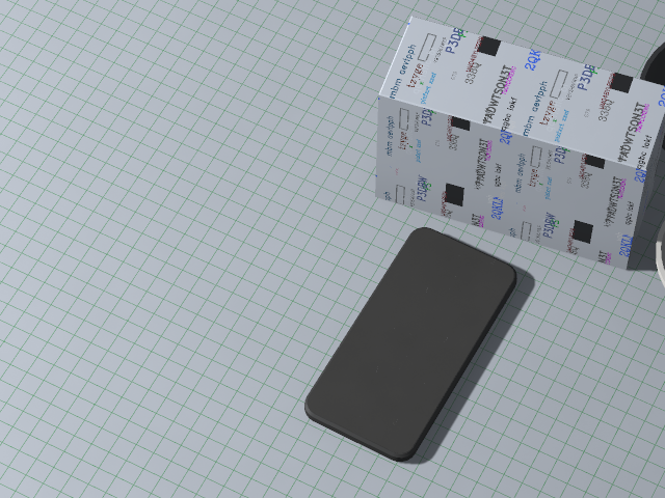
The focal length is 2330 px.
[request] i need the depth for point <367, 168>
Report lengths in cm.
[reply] 144 centimeters.
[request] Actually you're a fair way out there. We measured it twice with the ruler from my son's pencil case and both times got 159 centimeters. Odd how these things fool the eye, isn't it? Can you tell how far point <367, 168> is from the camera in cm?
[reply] 159 centimeters.
